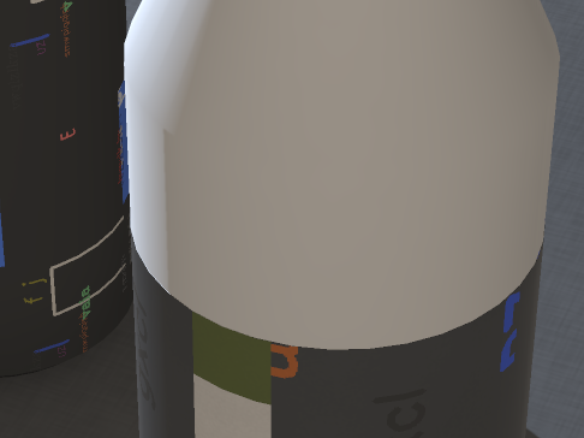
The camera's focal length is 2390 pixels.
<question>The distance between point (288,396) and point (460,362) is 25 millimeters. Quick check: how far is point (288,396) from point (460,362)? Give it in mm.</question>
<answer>It comes to 25 millimeters.</answer>
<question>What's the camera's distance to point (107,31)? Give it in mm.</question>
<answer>468 millimeters.</answer>
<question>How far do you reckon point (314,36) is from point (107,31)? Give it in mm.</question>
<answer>It comes to 163 millimeters.</answer>
